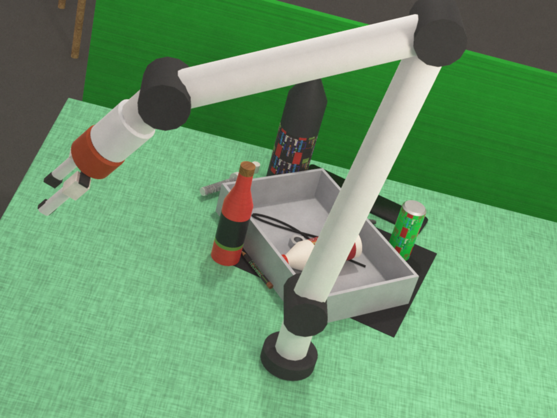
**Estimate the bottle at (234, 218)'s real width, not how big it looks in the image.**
6 centimetres

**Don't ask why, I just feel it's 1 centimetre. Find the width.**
6 centimetres

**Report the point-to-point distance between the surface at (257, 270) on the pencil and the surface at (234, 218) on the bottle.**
13 centimetres

